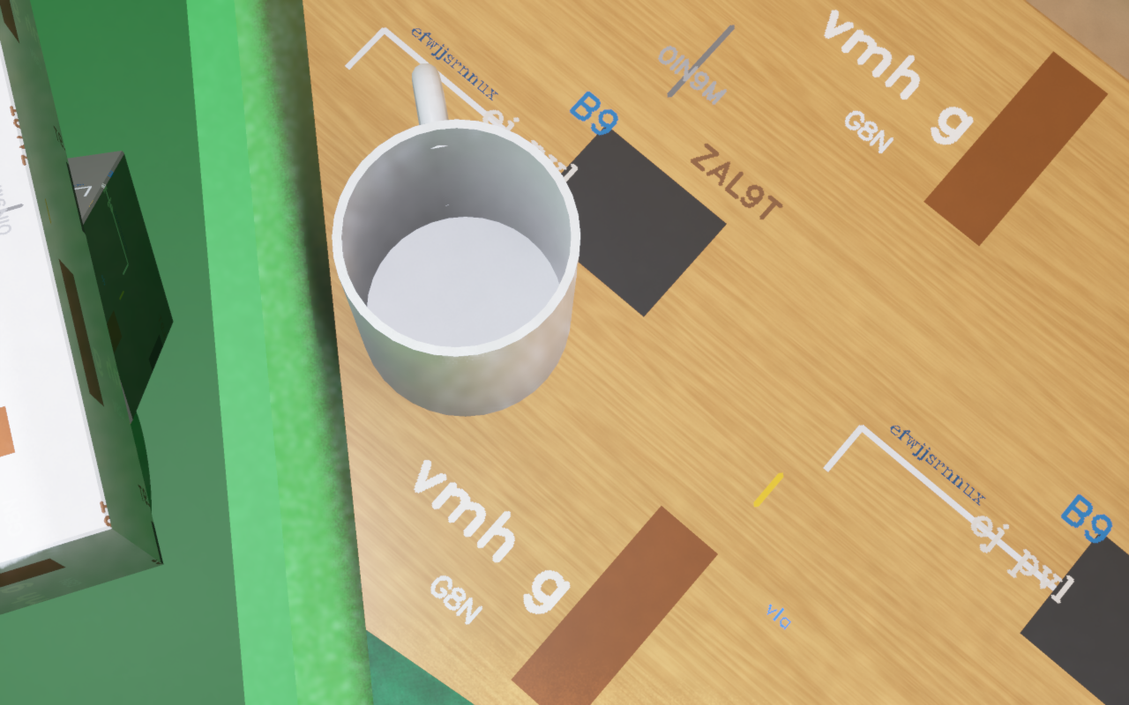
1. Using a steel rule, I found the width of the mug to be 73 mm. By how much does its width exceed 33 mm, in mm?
40 mm
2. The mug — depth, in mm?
roughly 516 mm
